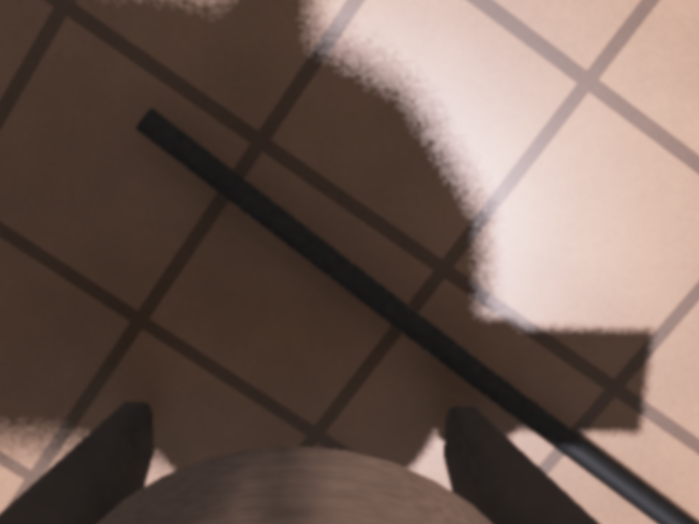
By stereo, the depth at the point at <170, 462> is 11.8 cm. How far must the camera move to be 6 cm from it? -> 5.8 cm
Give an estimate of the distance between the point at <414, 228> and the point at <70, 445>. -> 5.5 cm
